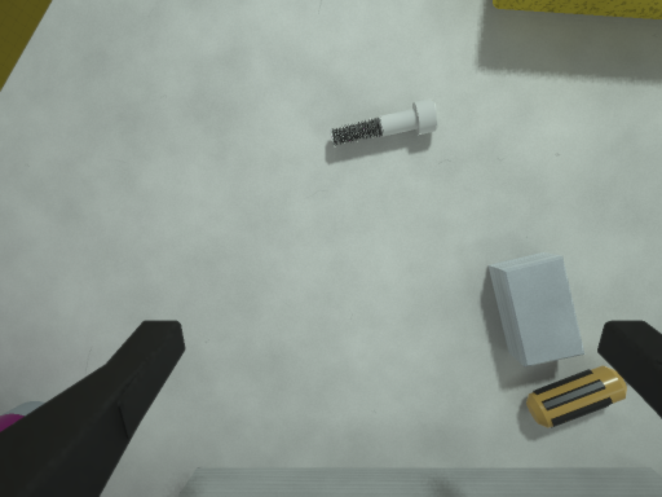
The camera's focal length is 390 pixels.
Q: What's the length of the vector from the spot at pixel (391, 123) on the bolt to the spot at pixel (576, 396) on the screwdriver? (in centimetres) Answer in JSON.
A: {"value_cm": 15.6}
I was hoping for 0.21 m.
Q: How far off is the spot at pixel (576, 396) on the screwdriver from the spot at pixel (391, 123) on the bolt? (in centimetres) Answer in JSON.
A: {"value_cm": 15.6}
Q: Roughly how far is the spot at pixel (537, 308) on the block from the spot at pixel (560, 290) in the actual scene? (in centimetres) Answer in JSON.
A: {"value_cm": 1.3}
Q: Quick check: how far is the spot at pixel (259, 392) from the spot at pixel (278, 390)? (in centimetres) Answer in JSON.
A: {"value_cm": 1.1}
